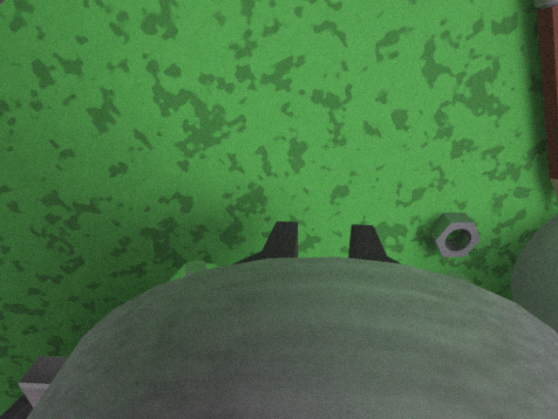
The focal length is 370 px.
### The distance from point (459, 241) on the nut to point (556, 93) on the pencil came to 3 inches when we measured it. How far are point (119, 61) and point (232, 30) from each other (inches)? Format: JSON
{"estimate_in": 1.7}

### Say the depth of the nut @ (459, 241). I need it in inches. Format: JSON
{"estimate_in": 6.9}

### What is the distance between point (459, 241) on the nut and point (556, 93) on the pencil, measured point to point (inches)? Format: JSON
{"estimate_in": 3}

